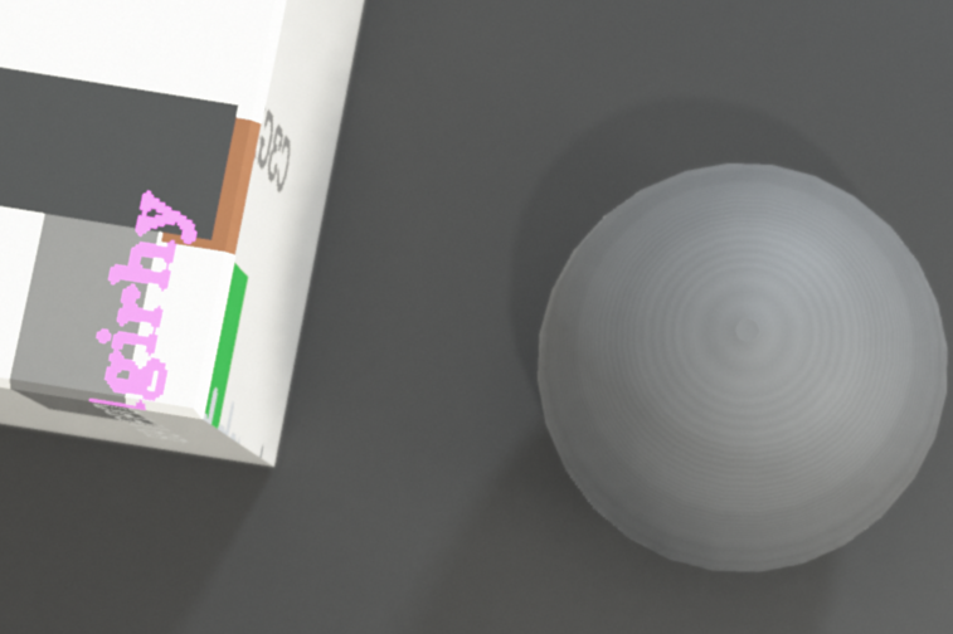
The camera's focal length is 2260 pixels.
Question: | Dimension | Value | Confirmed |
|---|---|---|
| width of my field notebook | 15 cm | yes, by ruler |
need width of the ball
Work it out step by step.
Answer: Depth ≈ 21.2 cm
Edges: (588, 235), (896, 499)
Size in the image = √((896 - 588)² + (499 - 235)²) = 406 px
Actual size = depth · size in the image / focal length = 21.2 · 406 / 2260 = 3.8 cm
